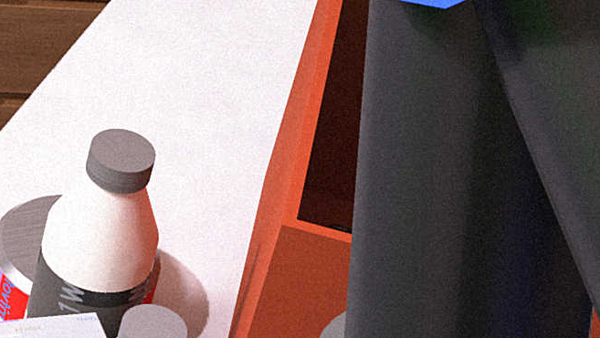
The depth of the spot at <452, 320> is 68.6 cm.
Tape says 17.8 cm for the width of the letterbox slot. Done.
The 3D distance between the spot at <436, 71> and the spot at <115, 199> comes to 59.4 cm.
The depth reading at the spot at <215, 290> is 141.7 cm.
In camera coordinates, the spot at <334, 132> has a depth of 146.5 cm.
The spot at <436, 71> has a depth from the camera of 65.5 cm.
